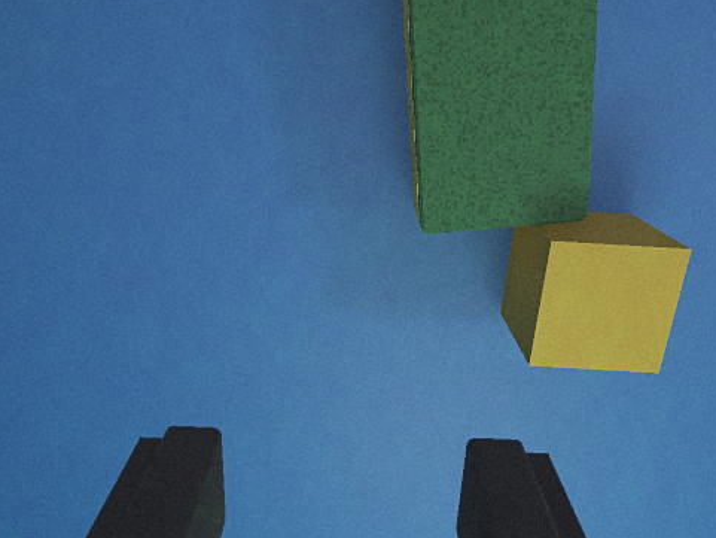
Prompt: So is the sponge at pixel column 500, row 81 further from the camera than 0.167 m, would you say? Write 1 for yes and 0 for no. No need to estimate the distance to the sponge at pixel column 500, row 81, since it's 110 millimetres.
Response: 0

